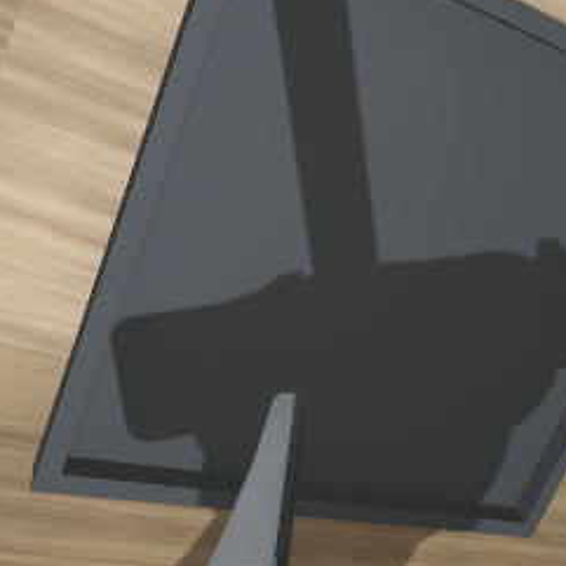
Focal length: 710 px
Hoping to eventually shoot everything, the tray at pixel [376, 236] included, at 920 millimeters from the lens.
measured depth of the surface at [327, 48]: 187 millimeters
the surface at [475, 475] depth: 271 millimeters
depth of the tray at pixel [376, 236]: 216 millimeters
